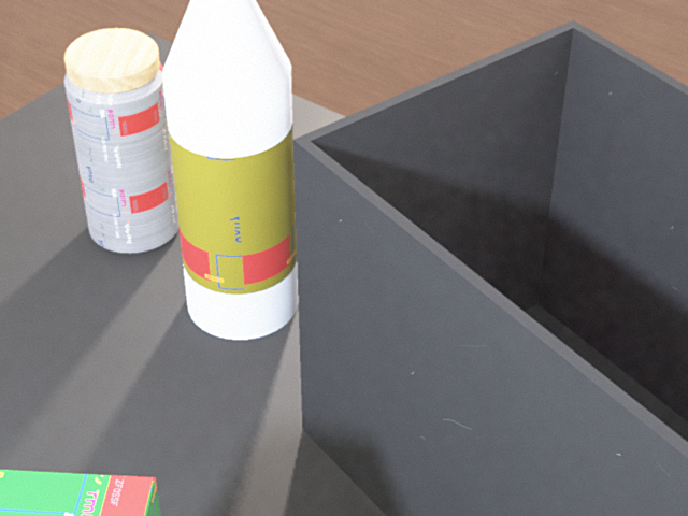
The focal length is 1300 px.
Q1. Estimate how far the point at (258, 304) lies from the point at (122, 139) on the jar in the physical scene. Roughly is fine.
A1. 14cm.

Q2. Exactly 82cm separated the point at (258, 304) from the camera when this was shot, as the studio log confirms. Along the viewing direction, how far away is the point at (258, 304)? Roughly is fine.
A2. 82cm.

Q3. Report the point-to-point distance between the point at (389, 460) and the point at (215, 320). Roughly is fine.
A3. 18cm.

